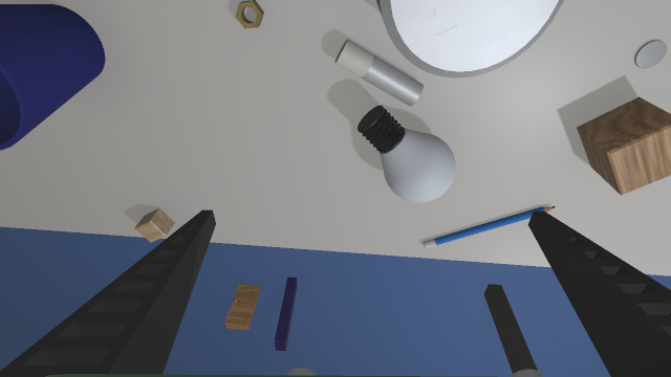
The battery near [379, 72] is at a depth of 24.6 centimetres.
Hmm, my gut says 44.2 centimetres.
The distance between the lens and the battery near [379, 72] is 24.6 centimetres.
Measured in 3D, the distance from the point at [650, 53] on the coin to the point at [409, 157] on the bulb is 18.2 centimetres.
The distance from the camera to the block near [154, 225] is 33.7 centimetres.
